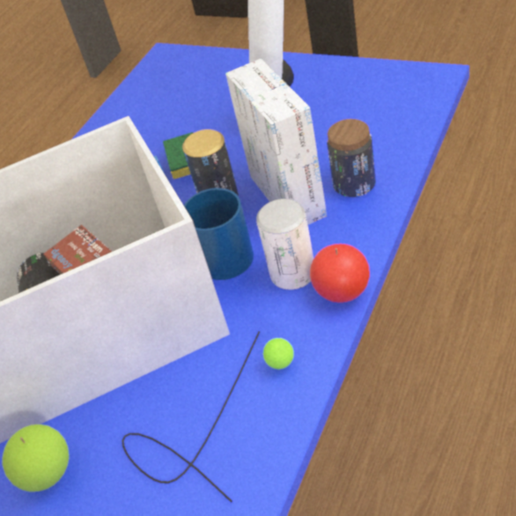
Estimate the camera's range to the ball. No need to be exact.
That's 0.95 meters.
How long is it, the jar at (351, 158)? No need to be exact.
close to 0.12 meters
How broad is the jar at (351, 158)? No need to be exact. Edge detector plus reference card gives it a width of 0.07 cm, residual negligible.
I think there's been a mix-up: it looks like 0.07 meters, not 0.07 cm.
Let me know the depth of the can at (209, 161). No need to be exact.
About 1.14 meters.
